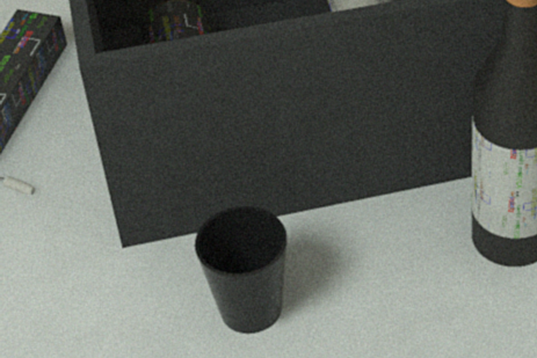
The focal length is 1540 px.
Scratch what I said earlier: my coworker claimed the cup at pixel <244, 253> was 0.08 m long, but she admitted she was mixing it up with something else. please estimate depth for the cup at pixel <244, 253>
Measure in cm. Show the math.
Real size ~ 10.7 cm
Edges: (241, 206), (241, 333)
Apparent size = 333 - 206 = 127 px
Distance from the camera = focal length * real size / apparent size = 1540 * 10.7 / 127 = 129.7 cm
